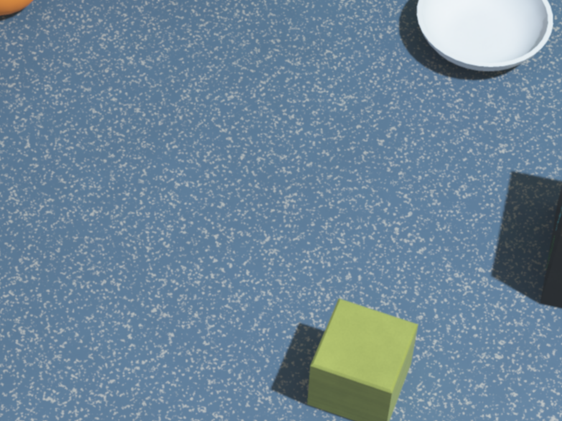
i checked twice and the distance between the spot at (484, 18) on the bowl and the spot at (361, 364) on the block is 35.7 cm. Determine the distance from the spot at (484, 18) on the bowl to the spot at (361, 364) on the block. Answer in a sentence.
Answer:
The vector from the spot at (484, 18) on the bowl to the spot at (361, 364) on the block has a length of 35.7 cm.
